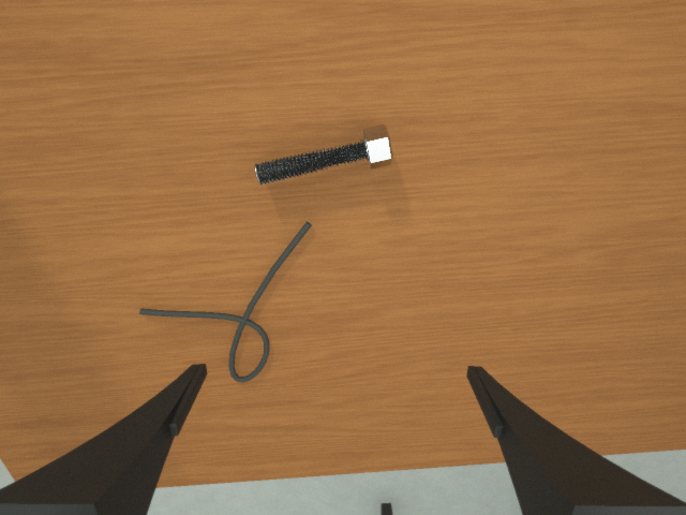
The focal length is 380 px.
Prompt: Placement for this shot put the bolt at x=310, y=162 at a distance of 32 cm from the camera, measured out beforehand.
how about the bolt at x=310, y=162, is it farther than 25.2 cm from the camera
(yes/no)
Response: Yes

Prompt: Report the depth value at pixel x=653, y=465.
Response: 211.6 cm

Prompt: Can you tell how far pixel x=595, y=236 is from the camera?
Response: 38.2 cm

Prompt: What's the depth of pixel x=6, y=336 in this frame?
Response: 40.4 cm

